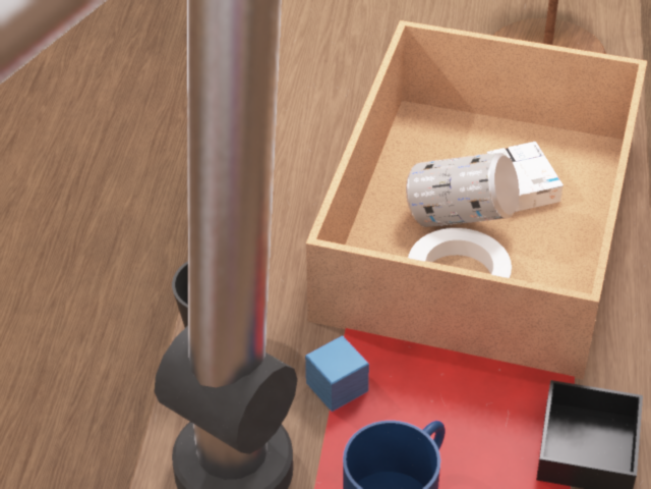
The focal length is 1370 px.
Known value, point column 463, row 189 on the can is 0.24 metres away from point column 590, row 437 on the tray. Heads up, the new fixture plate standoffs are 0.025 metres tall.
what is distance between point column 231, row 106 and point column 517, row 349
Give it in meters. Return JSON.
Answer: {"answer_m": 0.412}
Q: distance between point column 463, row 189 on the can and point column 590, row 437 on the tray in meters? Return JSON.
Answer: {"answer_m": 0.24}
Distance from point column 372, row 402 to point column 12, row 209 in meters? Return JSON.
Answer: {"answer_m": 1.06}
